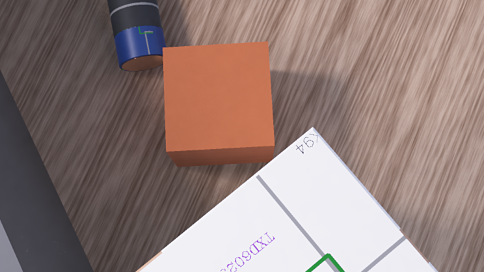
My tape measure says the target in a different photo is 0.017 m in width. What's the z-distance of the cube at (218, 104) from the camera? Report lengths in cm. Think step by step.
Real size ≈ 4.9 cm
Endpoints: (164, 107), (271, 101)
Size in the image = √((271 − 164)² + (107 − 101)²) = 107 px
Focal length ≈ 750 px
Depth = focal length × real size ÷ size in the image = 750 × 4.9 ÷ 107 = 34.3 cm
